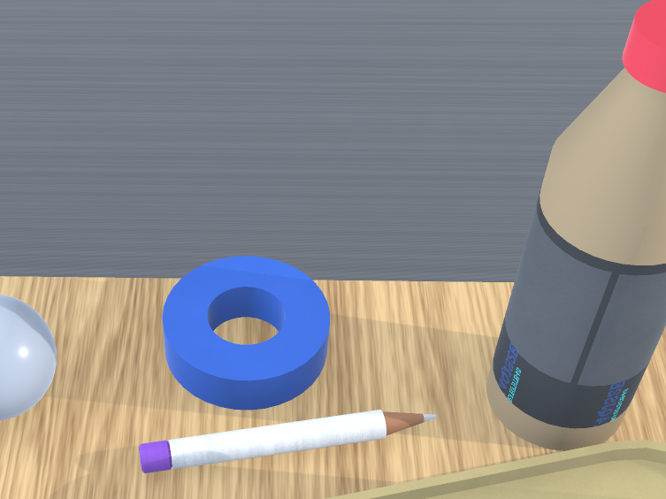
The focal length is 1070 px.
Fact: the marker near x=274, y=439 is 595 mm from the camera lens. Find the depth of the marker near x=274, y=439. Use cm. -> 59.5 cm
